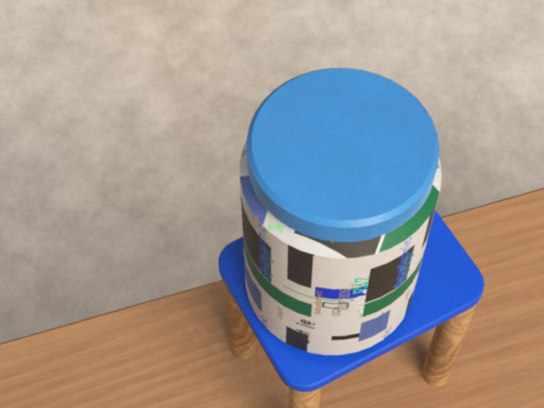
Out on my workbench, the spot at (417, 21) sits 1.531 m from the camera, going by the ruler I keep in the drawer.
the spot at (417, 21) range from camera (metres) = 1.531
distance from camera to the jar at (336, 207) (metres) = 0.389
